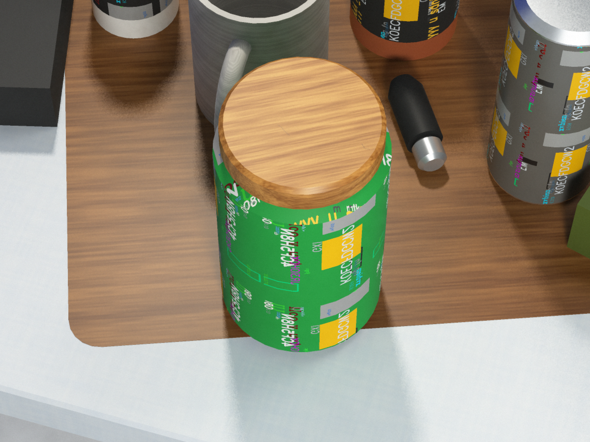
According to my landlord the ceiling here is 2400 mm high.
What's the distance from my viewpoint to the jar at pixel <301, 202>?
723 mm
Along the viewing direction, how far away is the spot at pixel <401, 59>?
920 mm
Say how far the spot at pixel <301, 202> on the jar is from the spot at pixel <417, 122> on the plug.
171 mm
